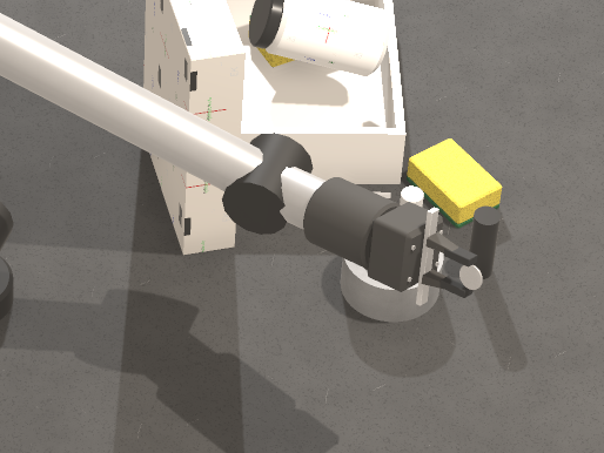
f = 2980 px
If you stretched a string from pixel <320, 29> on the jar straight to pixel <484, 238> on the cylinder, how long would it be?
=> approximately 30 cm
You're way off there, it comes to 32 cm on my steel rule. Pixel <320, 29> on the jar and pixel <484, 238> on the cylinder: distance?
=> 32 cm
